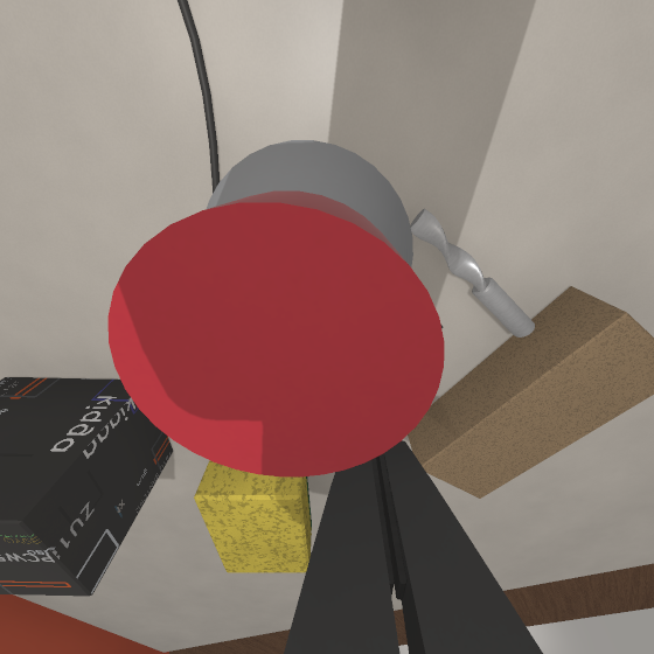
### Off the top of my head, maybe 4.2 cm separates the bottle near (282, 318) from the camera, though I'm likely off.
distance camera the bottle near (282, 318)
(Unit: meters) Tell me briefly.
Roughly 0.023 m from the viewpoint.

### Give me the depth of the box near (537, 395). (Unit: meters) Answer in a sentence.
The camera is 0.137 m from the box near (537, 395).

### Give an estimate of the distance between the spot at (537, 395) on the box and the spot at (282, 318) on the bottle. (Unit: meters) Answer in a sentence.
It's about 0.161 m.

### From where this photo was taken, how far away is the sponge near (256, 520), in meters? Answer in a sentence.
It's about 0.19 m away.

